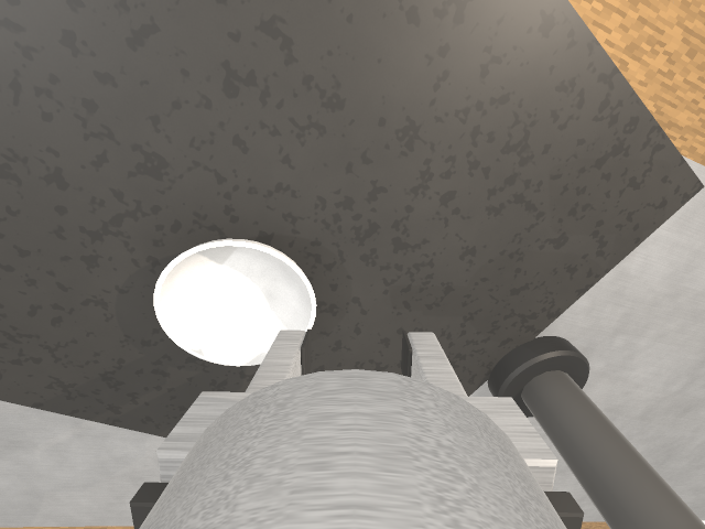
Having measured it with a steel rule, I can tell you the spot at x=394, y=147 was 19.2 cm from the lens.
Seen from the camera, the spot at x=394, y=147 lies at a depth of 19.2 cm.
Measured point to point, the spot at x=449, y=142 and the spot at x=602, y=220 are 14.1 cm apart.
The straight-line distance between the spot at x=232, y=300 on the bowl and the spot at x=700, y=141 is 168.1 cm.
